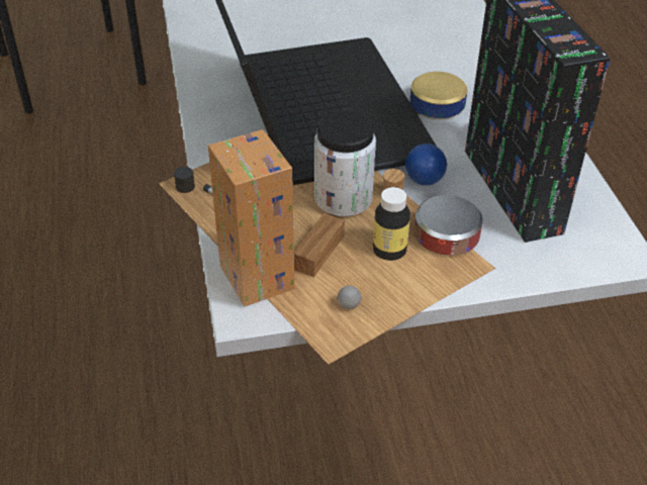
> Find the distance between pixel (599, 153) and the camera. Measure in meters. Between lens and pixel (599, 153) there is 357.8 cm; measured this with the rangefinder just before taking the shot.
3.578 metres
